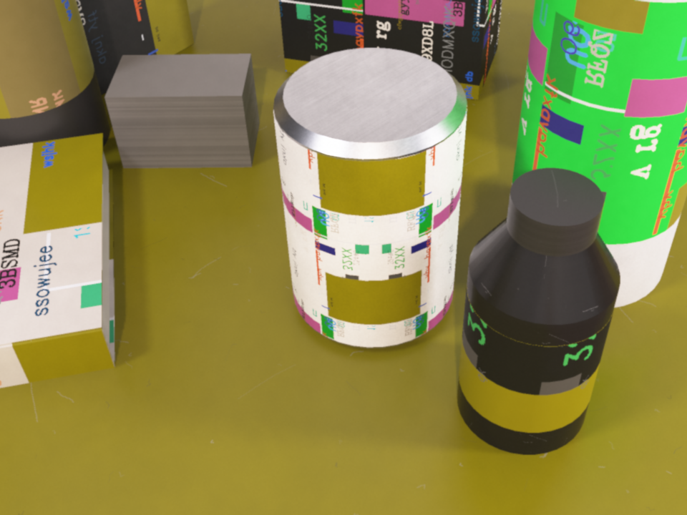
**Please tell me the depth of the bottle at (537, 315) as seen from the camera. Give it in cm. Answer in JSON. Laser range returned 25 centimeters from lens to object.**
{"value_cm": 25}

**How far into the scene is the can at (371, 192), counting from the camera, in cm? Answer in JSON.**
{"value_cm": 27.6}

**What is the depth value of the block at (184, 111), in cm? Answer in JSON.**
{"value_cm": 40.1}

